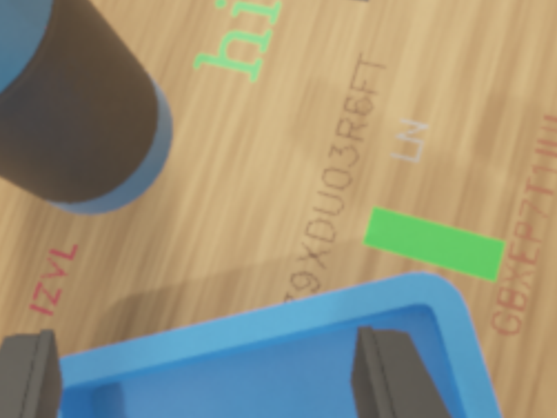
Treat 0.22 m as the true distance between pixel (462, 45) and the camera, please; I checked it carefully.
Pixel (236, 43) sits 0.23 m from the camera.
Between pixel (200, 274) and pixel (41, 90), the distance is 0.08 m.
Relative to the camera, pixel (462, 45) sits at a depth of 0.22 m.
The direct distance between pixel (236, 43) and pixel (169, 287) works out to 0.08 m.
